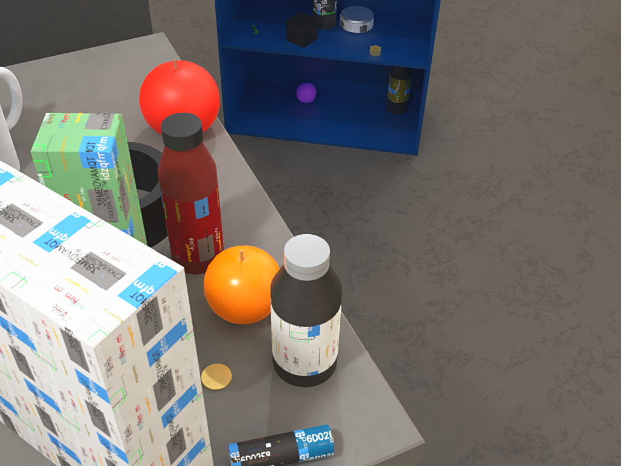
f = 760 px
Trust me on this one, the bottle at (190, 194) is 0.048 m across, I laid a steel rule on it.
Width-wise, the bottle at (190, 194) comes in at 0.048 m.
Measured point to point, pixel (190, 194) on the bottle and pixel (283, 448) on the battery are 0.22 m apart.
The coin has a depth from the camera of 0.625 m.
